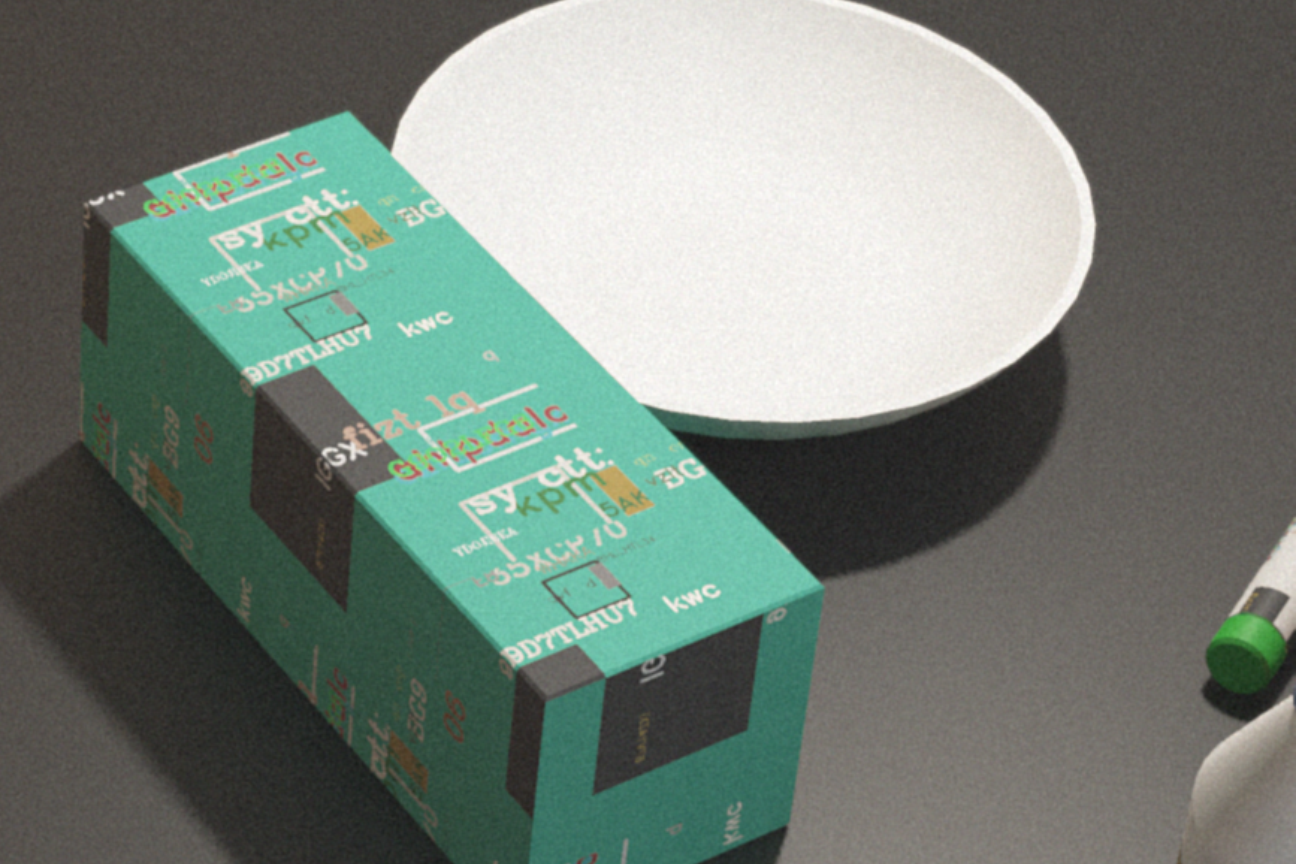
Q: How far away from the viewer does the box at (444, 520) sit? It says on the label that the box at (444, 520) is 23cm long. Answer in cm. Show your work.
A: True size = 23.0 cm (from the question)
Endpoints: (156, 178), (741, 842)
Apparent size = √((741 − 156)² + (842 − 178)²) = 885 px
Focal length ≈ 5360 px
Depth = focal length × true size / apparent size = 5360 × 23.0 / 885 = 139.3 cm
